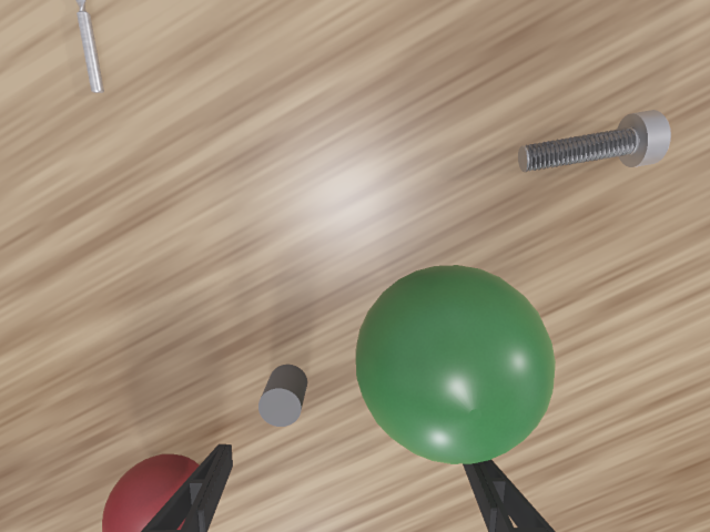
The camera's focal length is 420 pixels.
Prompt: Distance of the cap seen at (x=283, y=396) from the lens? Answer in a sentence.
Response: I'd say 16.6 cm.

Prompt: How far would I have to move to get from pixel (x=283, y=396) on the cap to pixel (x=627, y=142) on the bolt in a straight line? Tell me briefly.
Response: About 15.8 cm, straight-line.

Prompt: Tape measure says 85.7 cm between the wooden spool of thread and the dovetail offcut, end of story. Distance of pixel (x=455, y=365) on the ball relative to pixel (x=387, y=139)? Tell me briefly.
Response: Just about 9.1 cm.

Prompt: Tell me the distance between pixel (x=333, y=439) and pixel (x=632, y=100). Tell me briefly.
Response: Roughly 18.6 cm.

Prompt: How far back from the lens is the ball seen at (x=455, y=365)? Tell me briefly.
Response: Roughly 11.5 cm from the viewpoint.

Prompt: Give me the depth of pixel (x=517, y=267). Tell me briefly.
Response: Looks like 17.4 cm.

